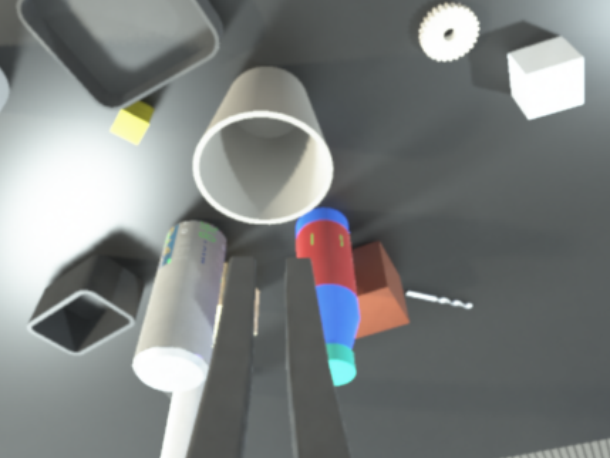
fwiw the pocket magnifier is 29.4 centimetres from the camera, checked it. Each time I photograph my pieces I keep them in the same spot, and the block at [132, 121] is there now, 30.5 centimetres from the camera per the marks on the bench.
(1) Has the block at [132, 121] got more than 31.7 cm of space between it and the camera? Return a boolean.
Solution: False
